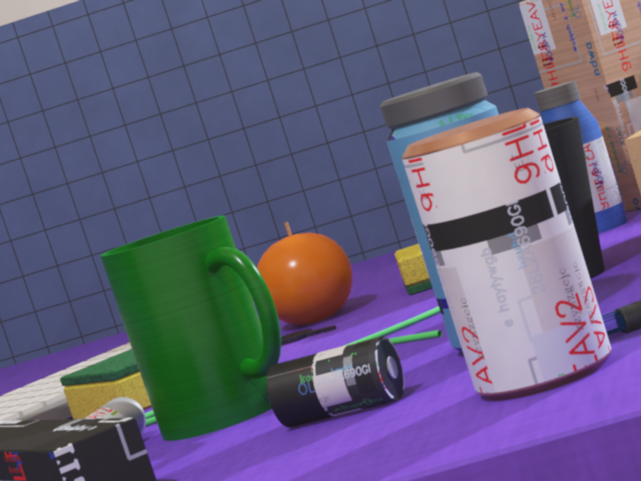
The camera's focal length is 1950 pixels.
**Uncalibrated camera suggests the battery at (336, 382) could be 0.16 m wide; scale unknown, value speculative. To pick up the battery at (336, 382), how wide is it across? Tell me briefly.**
The span of the battery at (336, 382) from edge to edge is 0.032 m.

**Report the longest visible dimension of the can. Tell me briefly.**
The true length of the can, not its pixel size, is 0.124 m.

